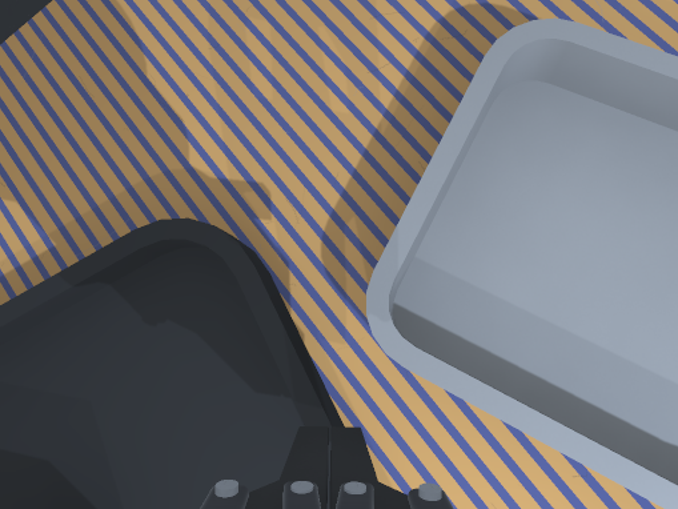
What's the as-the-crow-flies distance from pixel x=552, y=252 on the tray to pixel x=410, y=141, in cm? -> 6.8cm or so.
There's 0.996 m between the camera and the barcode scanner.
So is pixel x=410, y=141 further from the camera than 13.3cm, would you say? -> yep
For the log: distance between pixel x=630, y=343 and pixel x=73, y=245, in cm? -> Around 22cm.
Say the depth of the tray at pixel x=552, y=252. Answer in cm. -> The tray at pixel x=552, y=252 sits about 17.9cm away.
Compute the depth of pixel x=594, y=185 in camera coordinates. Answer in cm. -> Approximately 18cm.
